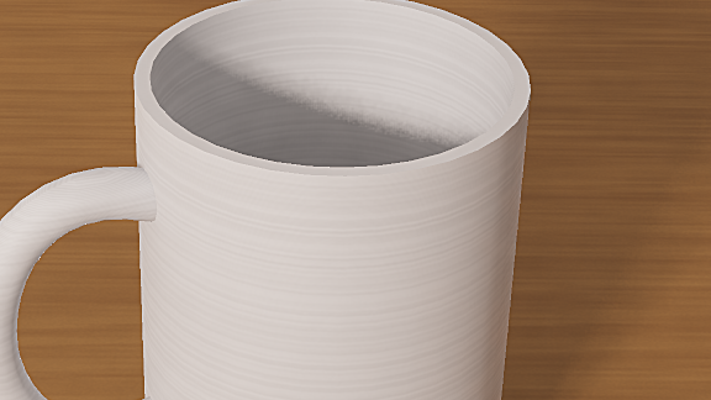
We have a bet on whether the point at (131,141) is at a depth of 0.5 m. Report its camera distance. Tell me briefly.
About 0.512 m from the camera.
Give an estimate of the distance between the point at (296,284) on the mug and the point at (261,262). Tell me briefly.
roughly 0.008 m
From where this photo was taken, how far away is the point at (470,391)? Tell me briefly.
0.352 m, roughly.
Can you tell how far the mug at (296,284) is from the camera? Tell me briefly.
Somewhere near 0.322 m.
